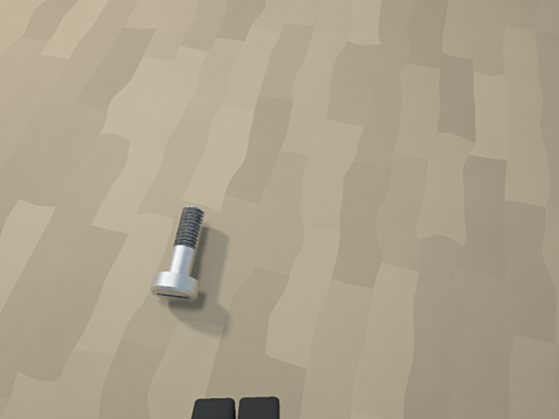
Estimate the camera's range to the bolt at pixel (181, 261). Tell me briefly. Close to 0.178 metres.
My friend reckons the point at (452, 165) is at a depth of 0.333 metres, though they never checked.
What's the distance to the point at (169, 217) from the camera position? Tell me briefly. It's roughly 0.203 metres from the lens.
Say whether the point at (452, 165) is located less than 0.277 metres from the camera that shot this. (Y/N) Y
